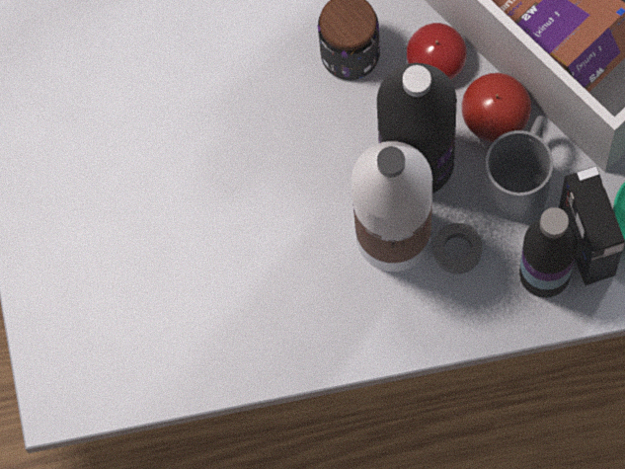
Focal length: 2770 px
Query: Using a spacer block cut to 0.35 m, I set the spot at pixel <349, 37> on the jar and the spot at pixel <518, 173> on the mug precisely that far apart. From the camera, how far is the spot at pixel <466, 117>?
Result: 4.28 m
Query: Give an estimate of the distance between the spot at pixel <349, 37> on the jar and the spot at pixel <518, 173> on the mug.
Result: 0.35 m
